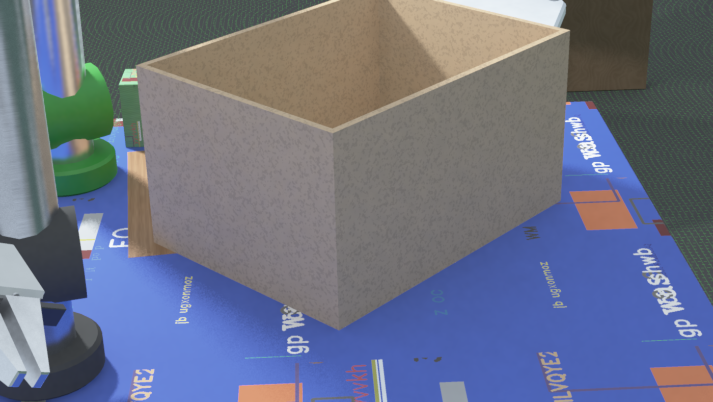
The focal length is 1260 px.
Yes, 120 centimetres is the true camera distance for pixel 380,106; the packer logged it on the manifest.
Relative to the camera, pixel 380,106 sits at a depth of 120 centimetres.
